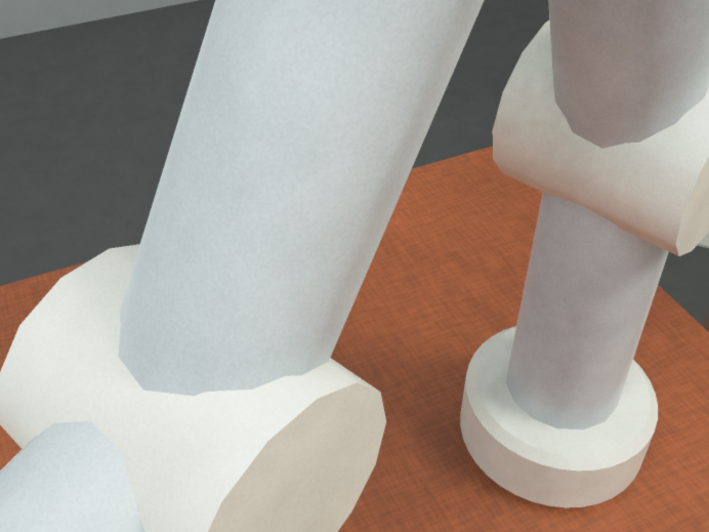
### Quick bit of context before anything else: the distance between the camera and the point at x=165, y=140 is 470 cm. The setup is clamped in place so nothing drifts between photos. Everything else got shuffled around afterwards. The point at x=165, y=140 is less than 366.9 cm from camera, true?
no

